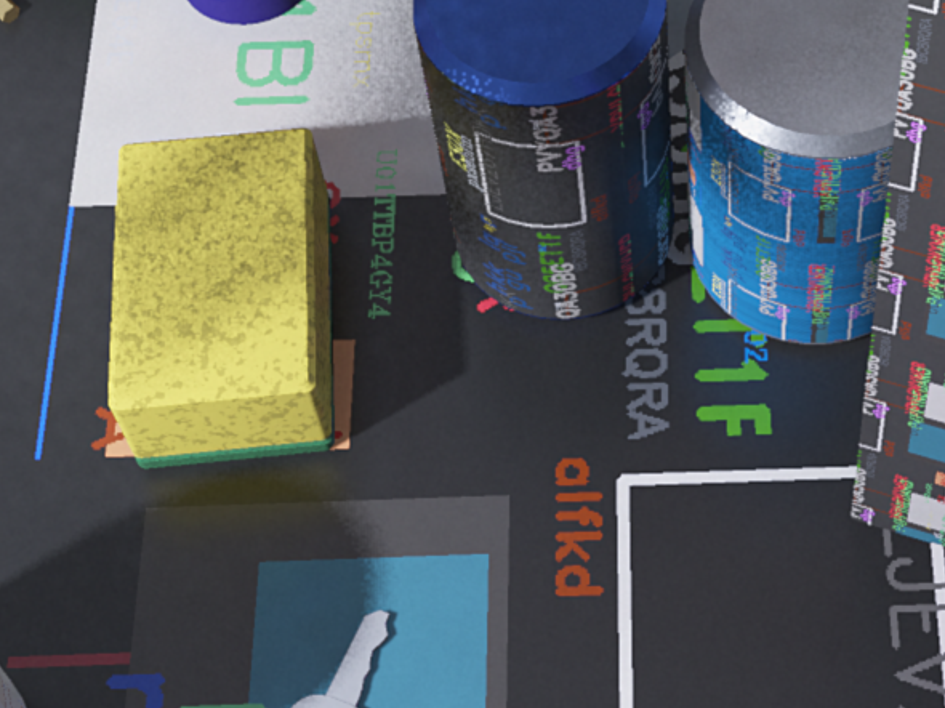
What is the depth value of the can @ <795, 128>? Close to 592 millimeters.
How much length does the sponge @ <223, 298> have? Around 93 millimeters long.
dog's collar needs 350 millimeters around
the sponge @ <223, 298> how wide roughly 60 millimeters
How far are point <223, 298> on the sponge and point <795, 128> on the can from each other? roughly 172 millimeters
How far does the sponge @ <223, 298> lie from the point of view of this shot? That's 645 millimeters.
